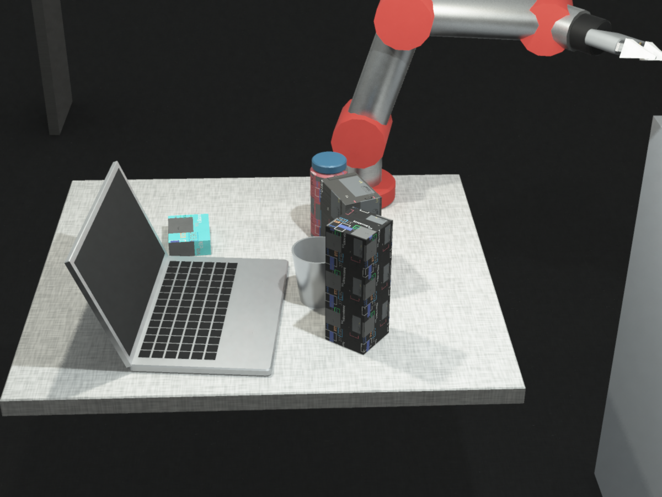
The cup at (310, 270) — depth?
170cm
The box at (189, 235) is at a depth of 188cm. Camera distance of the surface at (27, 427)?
269cm
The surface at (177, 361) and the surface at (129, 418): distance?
117cm
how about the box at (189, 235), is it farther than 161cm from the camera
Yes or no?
Yes
